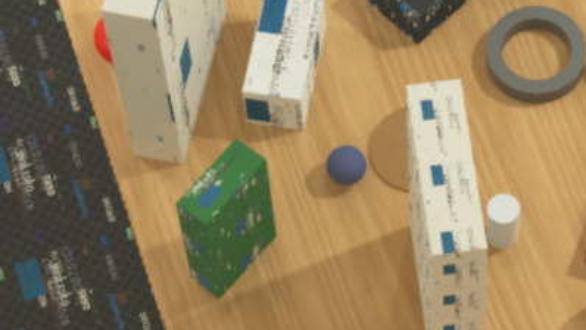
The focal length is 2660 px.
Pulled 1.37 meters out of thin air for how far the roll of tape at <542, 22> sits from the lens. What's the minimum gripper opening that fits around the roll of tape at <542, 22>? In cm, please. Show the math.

Distance ≈ 286.2 cm
Endpoints: (486, 55), (585, 55)
Size in the image = 585 - 486 = 99 px
Actual size = distance * size in the image / focal length = 286.2 * 99 / 2660 = 10.7 cm
